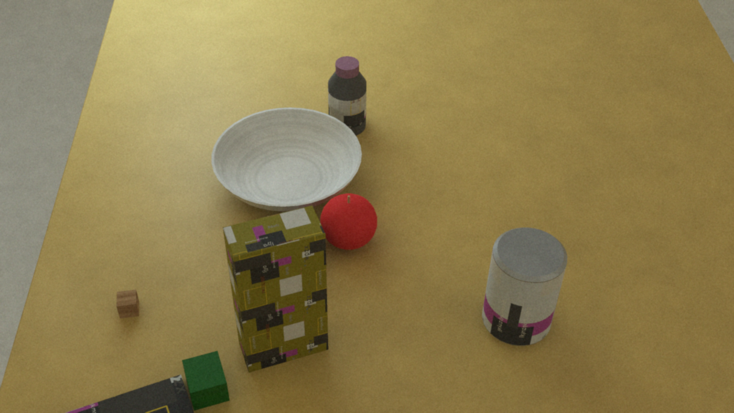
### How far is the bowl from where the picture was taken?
1144 mm

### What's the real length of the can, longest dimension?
125 mm

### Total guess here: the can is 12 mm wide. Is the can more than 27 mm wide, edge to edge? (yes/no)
yes

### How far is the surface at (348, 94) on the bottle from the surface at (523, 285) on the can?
383 mm

